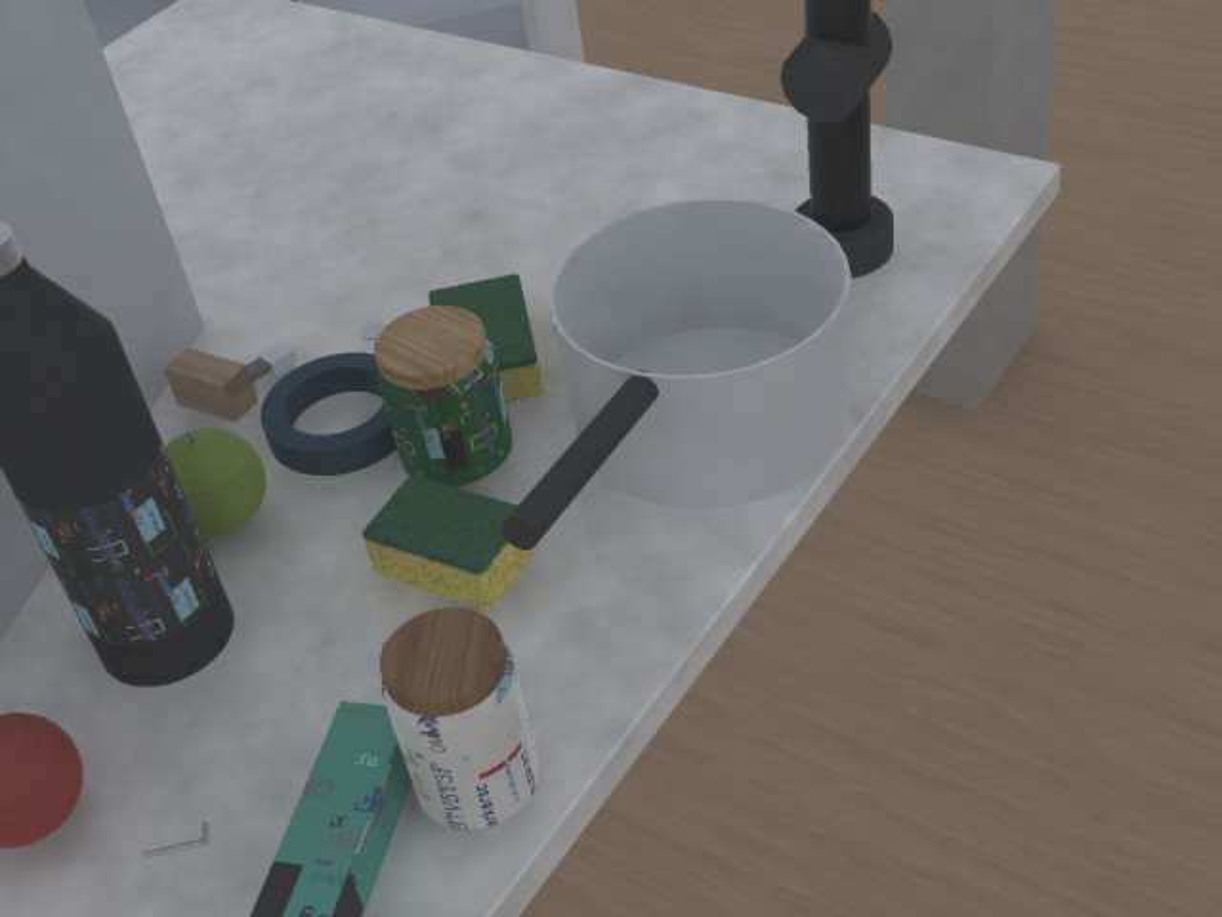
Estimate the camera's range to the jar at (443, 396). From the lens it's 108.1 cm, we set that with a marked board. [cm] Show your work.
Depth ~ 108.1 cm (your figure)
Answer: 108.1 cm
